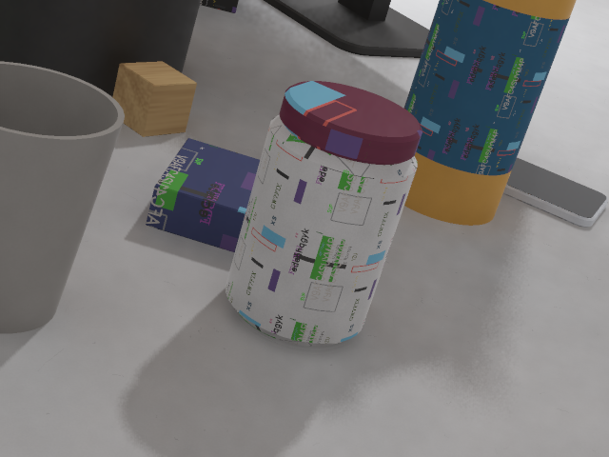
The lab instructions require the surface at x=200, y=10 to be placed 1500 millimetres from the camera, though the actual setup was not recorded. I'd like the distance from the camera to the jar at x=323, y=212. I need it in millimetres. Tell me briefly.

Roughly 547 millimetres from the viewpoint.

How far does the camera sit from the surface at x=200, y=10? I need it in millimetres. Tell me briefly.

Its depth is about 1100 millimetres.

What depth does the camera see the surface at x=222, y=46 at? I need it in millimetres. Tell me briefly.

Approximately 1016 millimetres.

